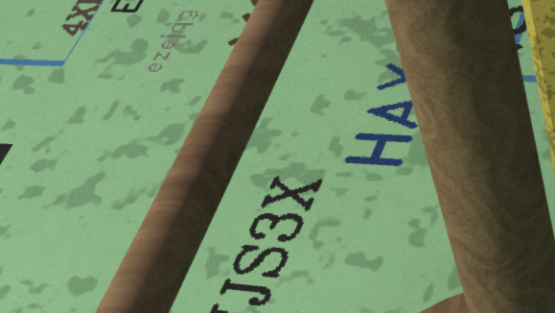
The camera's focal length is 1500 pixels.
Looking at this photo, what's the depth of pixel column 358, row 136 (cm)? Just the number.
42.4
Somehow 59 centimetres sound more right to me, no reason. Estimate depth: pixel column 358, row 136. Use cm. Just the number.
42.4
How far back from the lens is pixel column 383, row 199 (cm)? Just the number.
40.3
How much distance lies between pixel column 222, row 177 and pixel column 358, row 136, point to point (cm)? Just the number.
30
